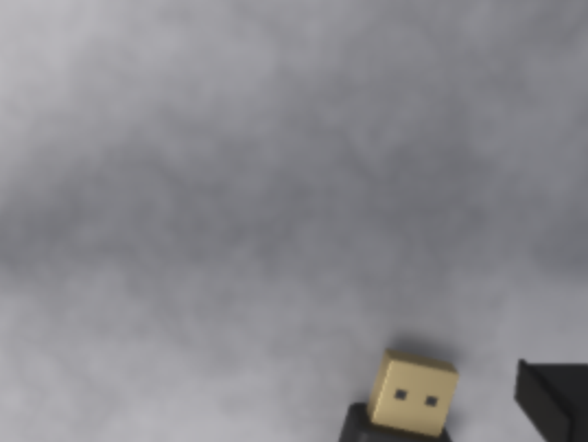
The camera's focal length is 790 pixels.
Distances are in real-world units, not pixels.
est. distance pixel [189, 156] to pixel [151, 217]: 12mm
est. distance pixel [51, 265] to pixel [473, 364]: 75mm
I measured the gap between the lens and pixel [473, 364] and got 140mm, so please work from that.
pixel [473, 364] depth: 140mm
